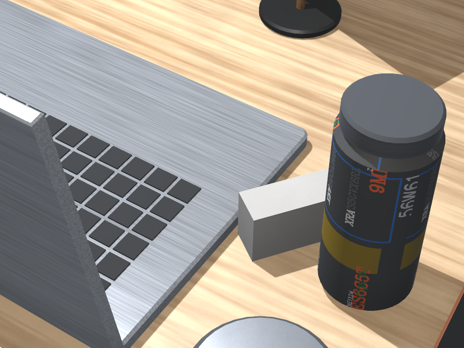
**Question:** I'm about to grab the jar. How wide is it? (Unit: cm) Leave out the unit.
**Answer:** 5.8

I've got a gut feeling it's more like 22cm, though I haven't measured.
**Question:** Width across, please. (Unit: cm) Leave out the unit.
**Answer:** 5.8

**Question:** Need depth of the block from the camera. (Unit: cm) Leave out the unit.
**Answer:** 59

